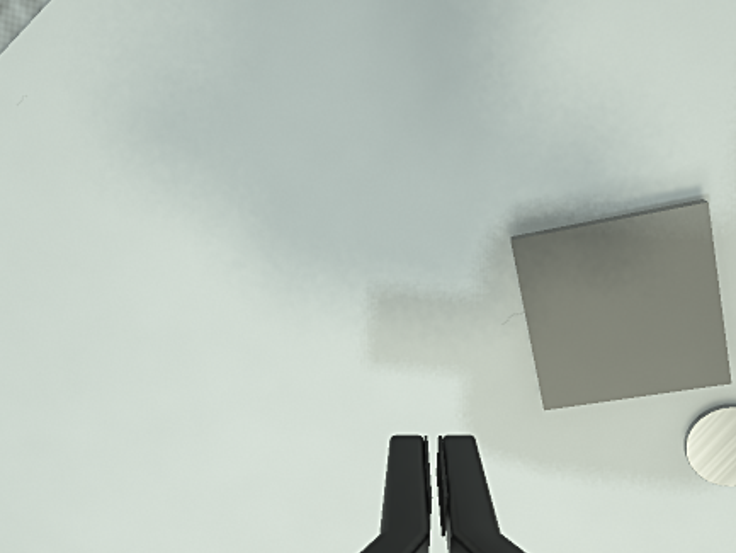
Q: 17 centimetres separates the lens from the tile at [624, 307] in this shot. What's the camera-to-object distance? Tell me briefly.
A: Using the given value, 17 centimetres.
